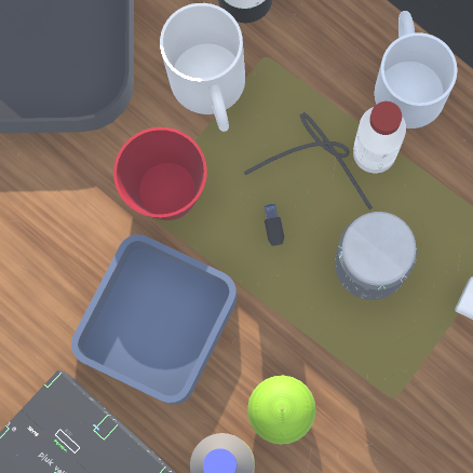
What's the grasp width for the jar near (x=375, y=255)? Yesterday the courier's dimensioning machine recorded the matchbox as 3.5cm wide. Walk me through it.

Distance ≈ 108.2 cm
Edges: (340, 238), (410, 273)
Size in the image = √((410 − 340)² + (273 − 238)²) = 78 px
Focal length ≈ 1120 px
Actual size = distance × size in the image / focal length = 108.2 × 78 / 1120 = 7.5 cm
